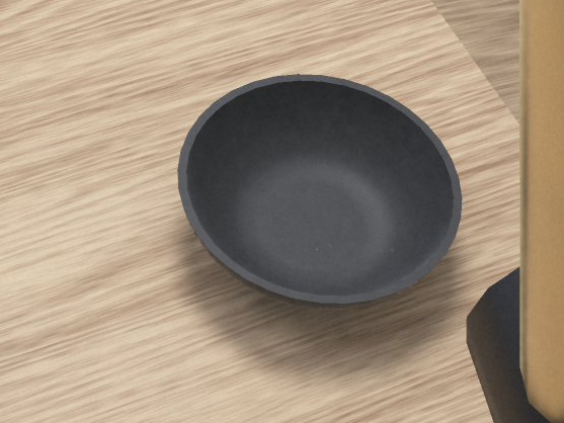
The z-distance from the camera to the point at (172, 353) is 692 millimeters.
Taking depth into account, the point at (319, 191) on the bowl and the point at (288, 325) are 56 millimeters apart.
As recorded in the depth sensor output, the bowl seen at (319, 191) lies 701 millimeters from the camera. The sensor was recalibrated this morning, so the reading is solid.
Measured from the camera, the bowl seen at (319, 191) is 701 millimeters away.
